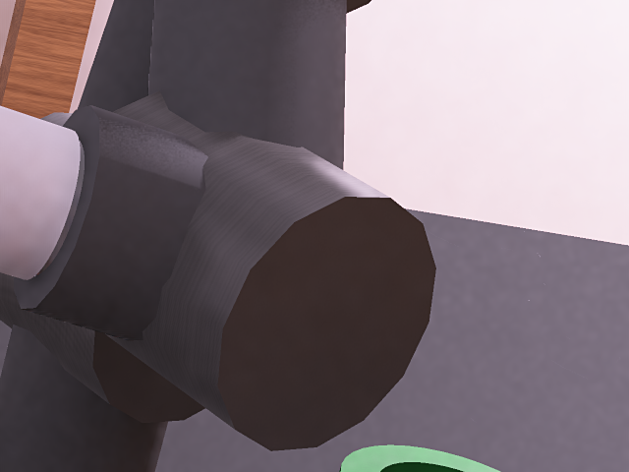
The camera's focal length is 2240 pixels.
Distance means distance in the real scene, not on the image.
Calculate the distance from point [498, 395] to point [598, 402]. 7.2 cm
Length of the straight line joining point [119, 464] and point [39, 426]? 3.7 cm
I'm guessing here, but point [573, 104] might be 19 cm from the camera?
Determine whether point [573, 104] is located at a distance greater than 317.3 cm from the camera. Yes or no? Yes
